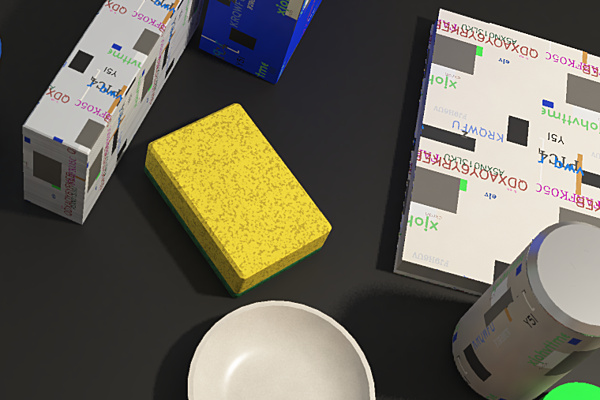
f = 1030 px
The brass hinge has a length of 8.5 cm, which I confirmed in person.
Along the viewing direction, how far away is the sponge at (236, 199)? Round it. That's 61 cm.
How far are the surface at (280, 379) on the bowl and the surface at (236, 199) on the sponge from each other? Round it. Roughly 11 cm in a straight line.
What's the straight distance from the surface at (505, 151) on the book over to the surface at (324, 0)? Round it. Close to 17 cm.
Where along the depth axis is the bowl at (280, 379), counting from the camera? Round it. It's 59 cm away.
